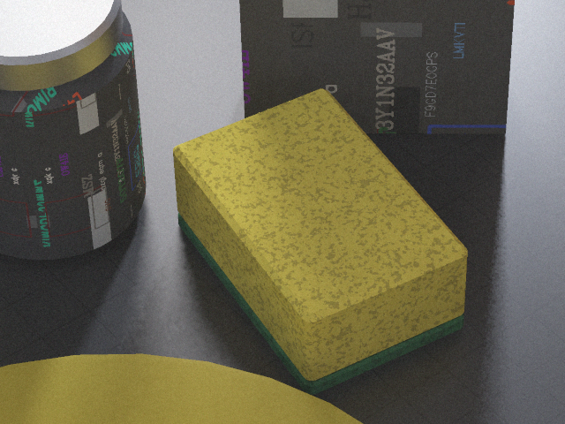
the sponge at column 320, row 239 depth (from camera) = 74 centimetres
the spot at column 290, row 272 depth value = 73 centimetres
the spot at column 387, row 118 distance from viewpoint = 82 centimetres
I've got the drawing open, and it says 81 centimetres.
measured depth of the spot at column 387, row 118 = 81 centimetres
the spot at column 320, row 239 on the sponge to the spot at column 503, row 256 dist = 8 centimetres
